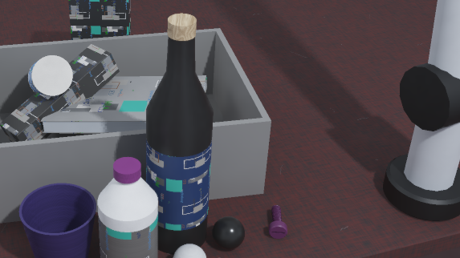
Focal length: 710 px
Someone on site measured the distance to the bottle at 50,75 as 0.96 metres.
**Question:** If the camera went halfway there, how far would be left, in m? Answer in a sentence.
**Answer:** That comes to 0.48 m.

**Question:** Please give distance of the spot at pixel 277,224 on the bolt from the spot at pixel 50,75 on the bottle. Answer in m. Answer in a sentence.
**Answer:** It comes to 0.356 m.

